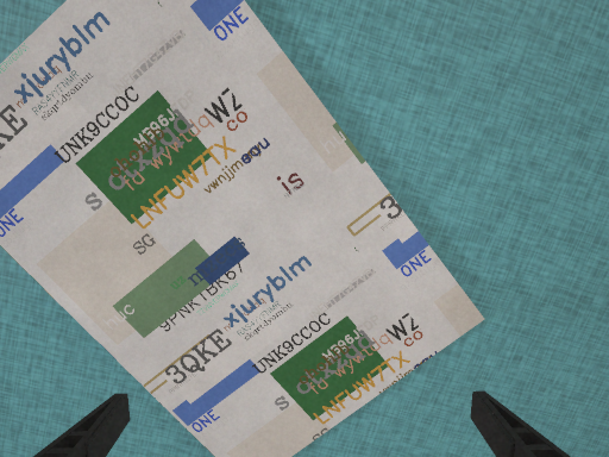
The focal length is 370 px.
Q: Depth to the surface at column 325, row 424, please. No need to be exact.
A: about 21 cm
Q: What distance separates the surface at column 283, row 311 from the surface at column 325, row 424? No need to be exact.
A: about 7 cm
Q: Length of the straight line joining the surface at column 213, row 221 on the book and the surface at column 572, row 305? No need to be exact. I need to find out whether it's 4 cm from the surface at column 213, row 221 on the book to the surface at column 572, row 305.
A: about 21 cm
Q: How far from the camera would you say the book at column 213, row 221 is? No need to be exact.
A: about 19 cm
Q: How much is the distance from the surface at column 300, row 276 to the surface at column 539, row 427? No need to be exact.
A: about 18 cm
